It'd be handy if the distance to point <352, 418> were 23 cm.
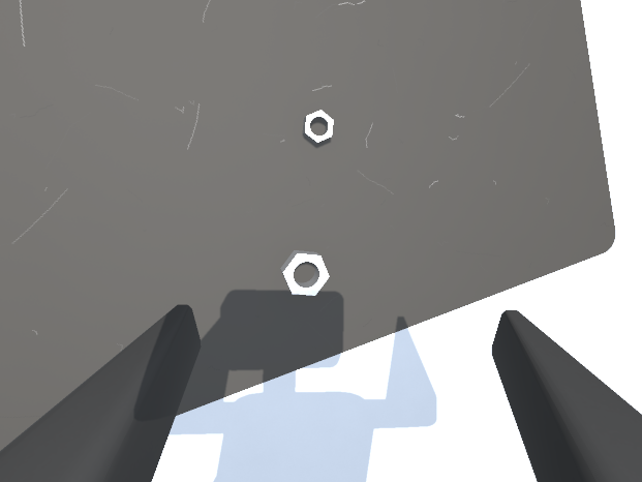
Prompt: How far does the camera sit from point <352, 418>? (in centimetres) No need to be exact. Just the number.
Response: 22

